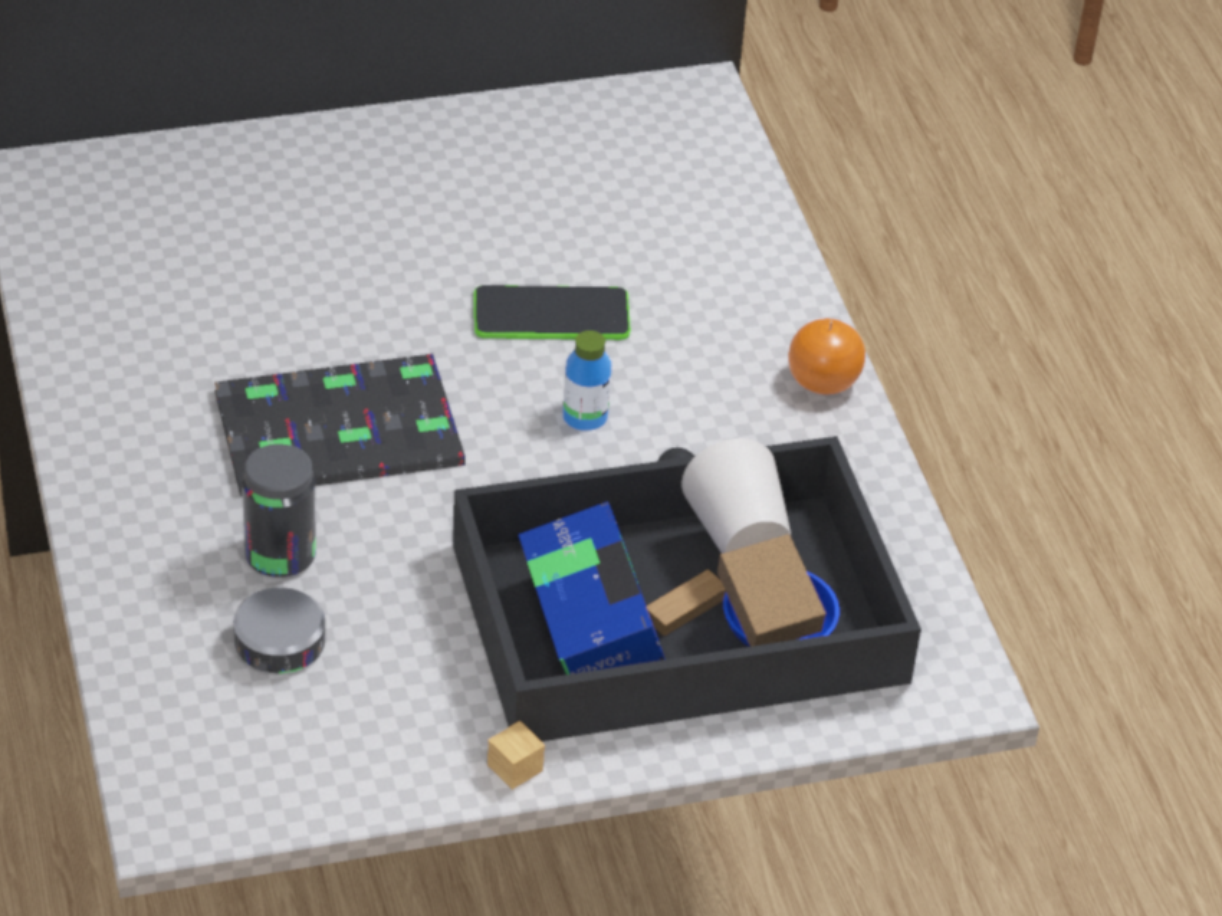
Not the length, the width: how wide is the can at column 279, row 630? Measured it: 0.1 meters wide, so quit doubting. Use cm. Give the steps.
True size ≈ 10.0 cm (as stated)
No estimate is needed, so the answer is 10.0 cm.
